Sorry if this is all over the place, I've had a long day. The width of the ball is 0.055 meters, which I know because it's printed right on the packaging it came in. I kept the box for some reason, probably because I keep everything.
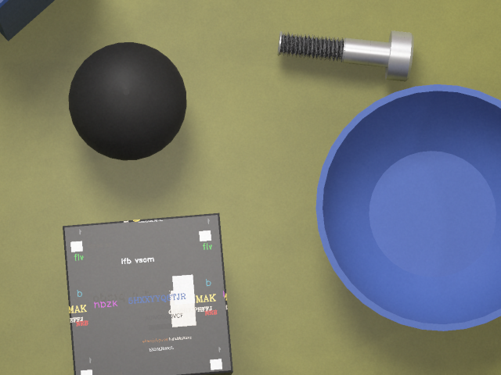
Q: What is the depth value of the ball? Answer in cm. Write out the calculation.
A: Physical span = 5.5 cm (given)
Opposite edges: (69, 101), (185, 101)
Span in pixels = 185 - 69 = 116 px
Focal length ≈ 2220 px
Depth = focal length * physical span / span in pixels = 2220 * 5.5 / 116 = 105.3 cm
